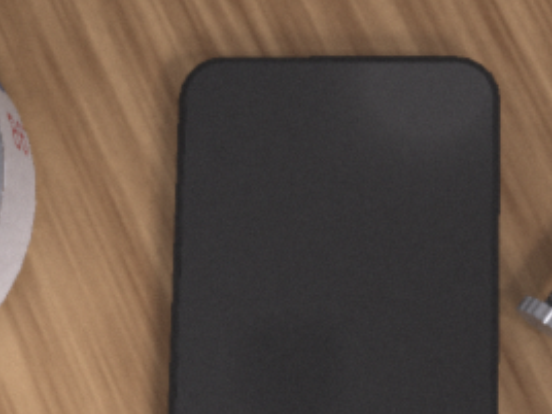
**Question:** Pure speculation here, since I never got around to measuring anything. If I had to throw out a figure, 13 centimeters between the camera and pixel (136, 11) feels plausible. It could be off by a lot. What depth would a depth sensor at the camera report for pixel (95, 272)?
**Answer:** 22.8 centimeters.

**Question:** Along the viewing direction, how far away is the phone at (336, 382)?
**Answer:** 21.5 centimeters.

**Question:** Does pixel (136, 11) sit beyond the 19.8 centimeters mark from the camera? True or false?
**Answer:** True.

